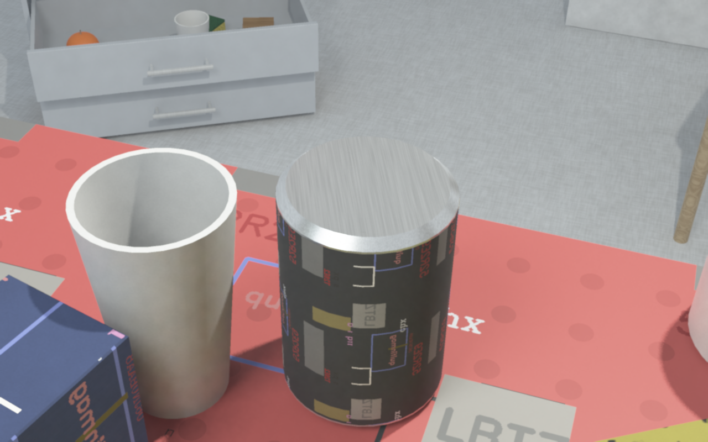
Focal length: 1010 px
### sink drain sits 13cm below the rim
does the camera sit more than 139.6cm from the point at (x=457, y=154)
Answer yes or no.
yes

